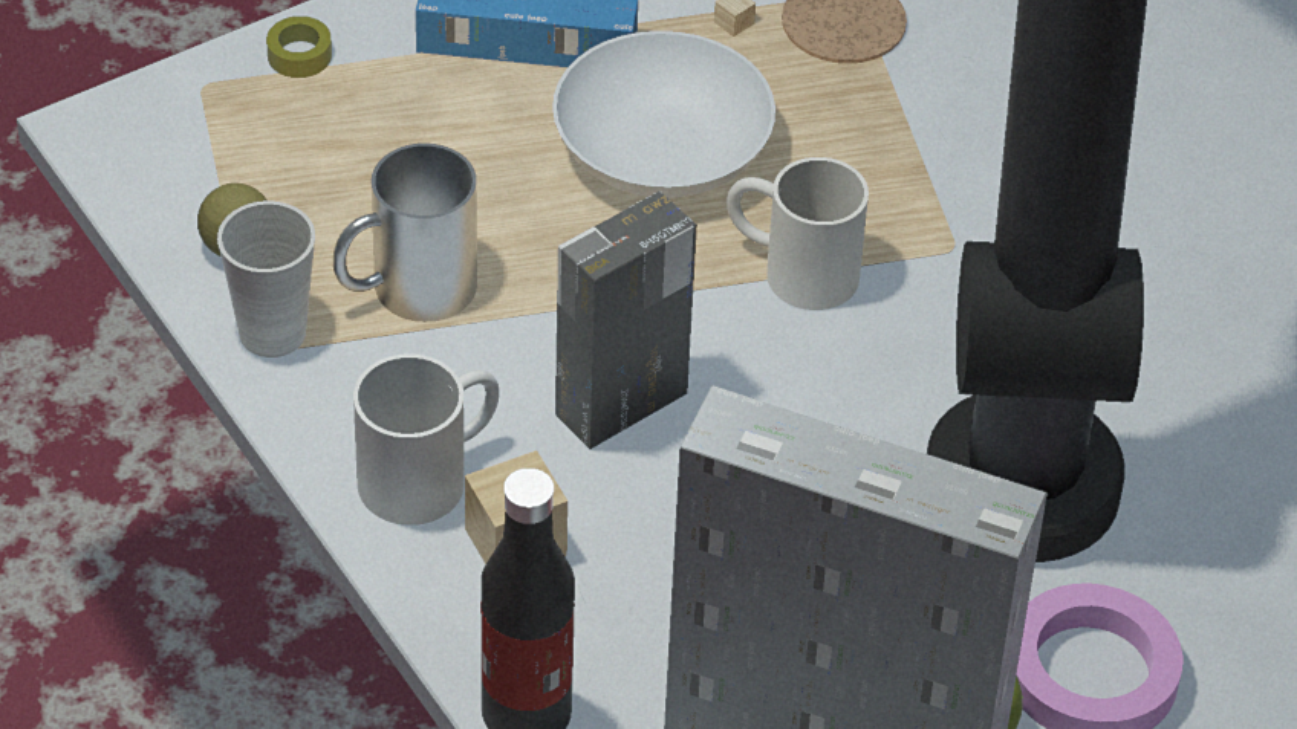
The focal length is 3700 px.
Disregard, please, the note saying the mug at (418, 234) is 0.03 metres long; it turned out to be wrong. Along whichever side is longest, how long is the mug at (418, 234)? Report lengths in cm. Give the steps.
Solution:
Depth ≈ 267.8 cm
Opposite edges: (385, 306), (464, 155)
Span in pixels = sqrt((464 - 385)^2 + (306 - 155)^2) = 170 px
Physical span = depth * span in pixels / focal length = 267.8 * 170 / 3700 = 12.3 cm
